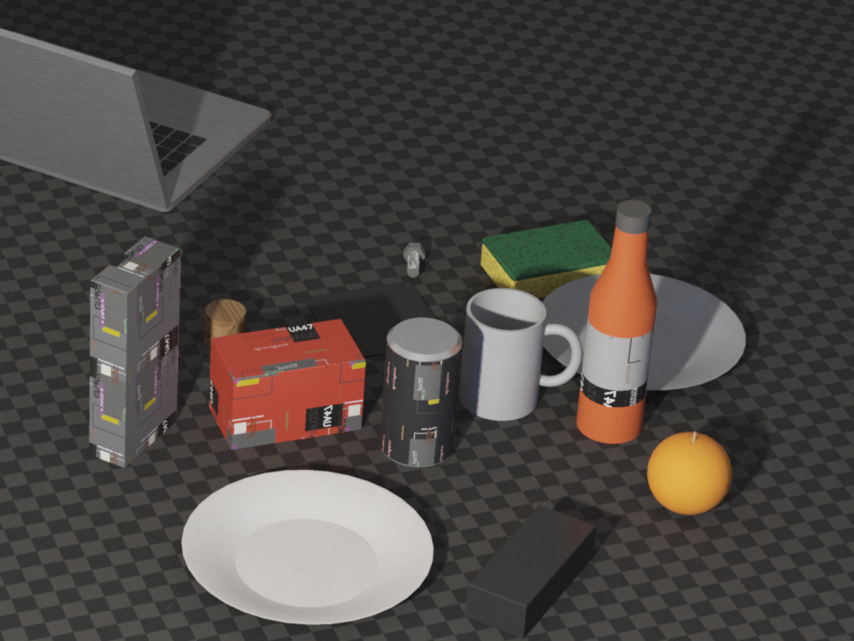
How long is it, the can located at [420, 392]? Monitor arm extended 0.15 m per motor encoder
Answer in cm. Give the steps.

Distance from the camera ≈ 285.3 cm
Opposite edges: (414, 467), (426, 317)
Span in pixels = √((426 - 414)² + (467 - 317)²) = 150 px
Focal length ≈ 3230 px
Actual span = distance from the camera × span in pixels / focal length = 285.3 × 150 / 3230 = 13.2 cm
